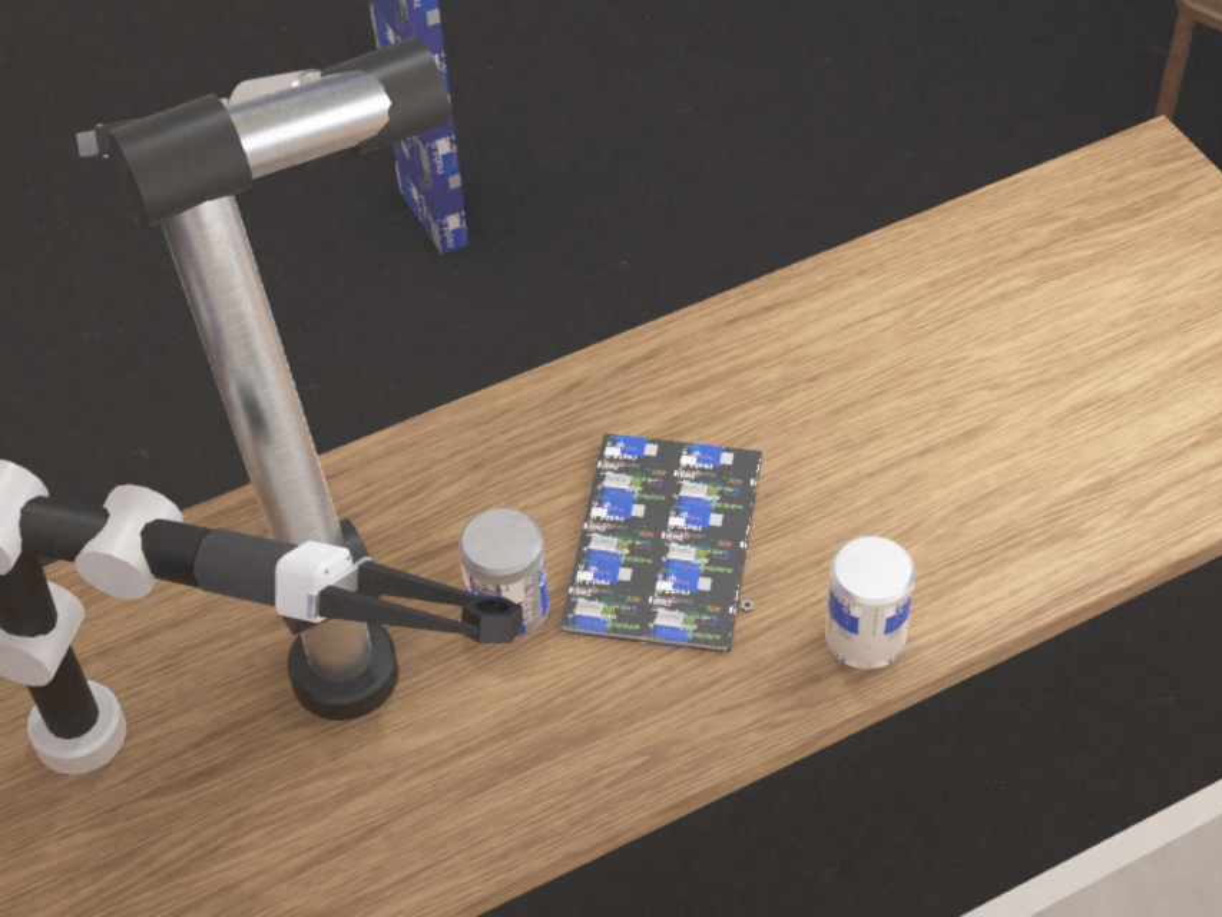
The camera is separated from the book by 1.92 m.
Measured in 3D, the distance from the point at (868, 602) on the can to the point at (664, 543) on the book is 0.24 m.
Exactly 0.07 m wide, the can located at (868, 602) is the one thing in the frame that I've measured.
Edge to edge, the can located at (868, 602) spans 0.07 m.
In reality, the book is 0.16 m wide.
